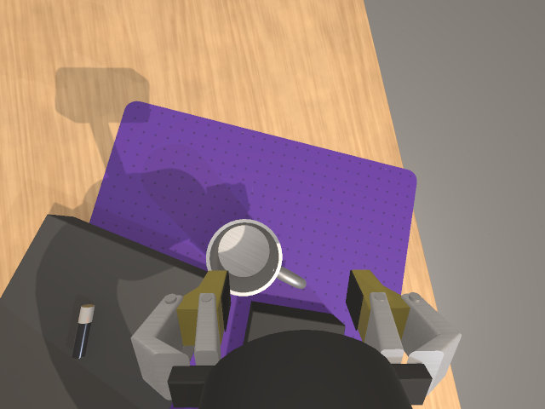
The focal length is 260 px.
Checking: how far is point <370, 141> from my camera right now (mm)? 341 mm
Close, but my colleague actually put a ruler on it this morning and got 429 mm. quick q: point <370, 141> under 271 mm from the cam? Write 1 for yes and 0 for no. 0
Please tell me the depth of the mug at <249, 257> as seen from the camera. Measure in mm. 378 mm
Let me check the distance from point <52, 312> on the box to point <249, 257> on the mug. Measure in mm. 241 mm
